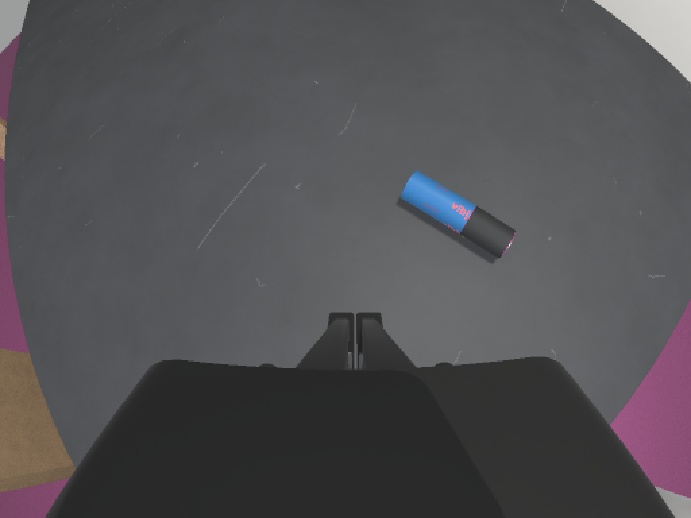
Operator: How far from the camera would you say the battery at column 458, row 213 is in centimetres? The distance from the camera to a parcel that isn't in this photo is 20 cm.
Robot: 18 cm
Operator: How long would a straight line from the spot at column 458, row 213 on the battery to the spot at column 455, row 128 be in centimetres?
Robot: 7 cm
